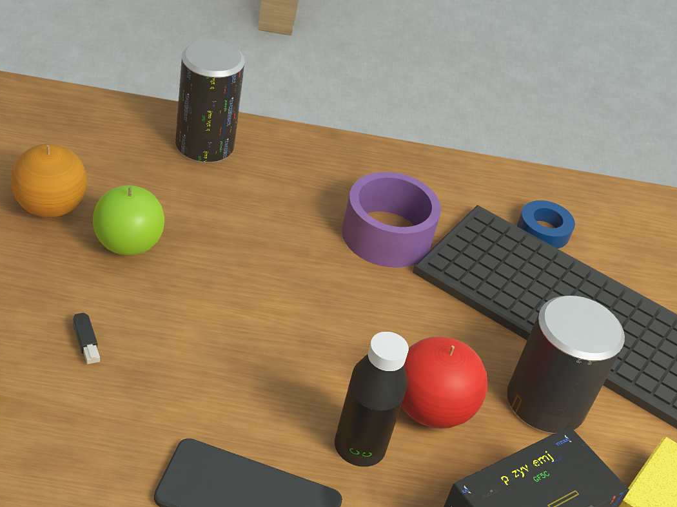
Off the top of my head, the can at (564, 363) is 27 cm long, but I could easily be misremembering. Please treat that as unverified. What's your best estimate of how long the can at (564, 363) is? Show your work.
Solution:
Depth ≈ 96.2 cm
Edge pixels: (532, 427), (594, 302)
Size in pixels = √((594 − 532)² + (427 − 302)²) = 140 px
Focal length ≈ 1090 px
Actual size = depth × size in pixels ÷ focal length = 96.2 × 140 ÷ 1090 = 12.4 cm
